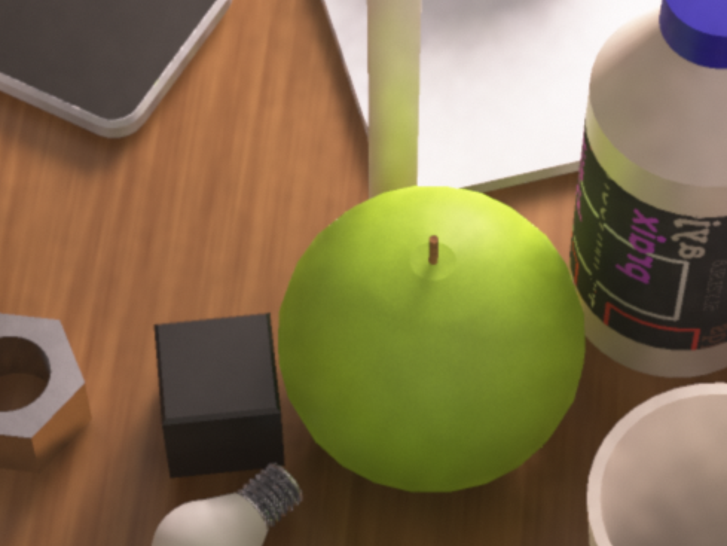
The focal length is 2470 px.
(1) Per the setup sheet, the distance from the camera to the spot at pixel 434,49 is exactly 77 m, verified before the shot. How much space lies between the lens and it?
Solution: That 77 m doesn't fit this picture. I'd estimate 77 cm.
